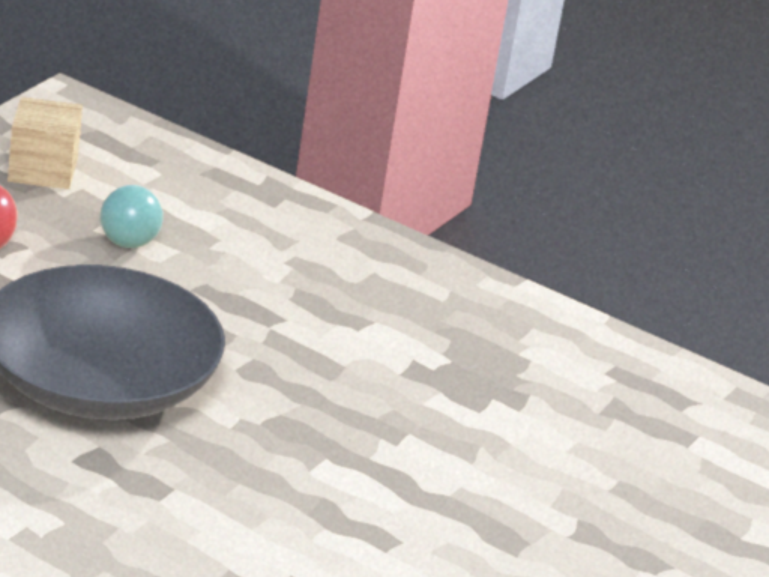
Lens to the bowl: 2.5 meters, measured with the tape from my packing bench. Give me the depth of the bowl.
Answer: 2.5 meters
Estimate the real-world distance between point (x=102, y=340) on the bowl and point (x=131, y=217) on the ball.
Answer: 0.16 meters
